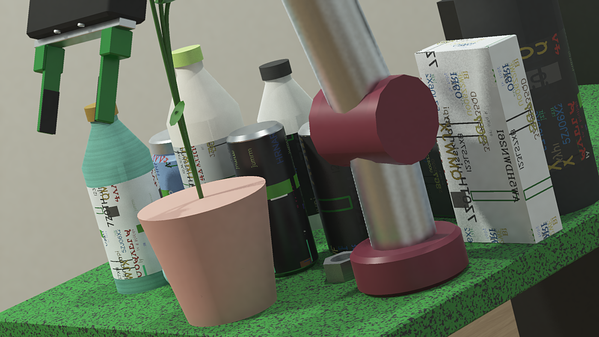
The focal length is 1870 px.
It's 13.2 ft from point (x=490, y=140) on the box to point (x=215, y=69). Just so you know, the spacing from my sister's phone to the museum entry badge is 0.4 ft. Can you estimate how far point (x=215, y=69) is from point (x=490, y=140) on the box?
13.2 ft, as you mentioned.
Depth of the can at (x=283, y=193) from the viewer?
Depth: 6.7 ft.
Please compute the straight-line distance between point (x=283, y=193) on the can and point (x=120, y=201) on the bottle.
I get 0.7 ft.
